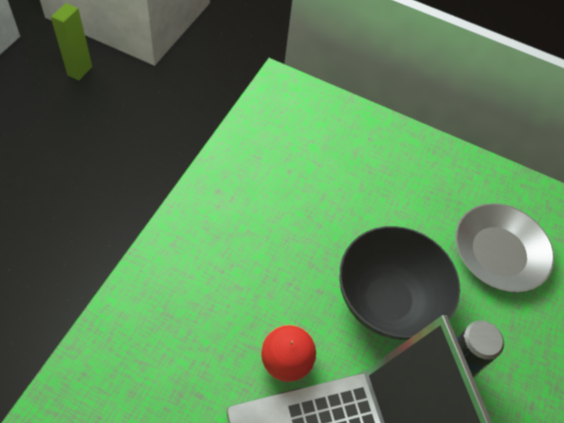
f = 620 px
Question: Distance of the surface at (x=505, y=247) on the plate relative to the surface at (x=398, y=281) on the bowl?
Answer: Just about 204mm.

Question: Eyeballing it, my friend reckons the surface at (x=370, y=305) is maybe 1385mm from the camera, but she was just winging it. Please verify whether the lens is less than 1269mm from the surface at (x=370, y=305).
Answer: Yes.

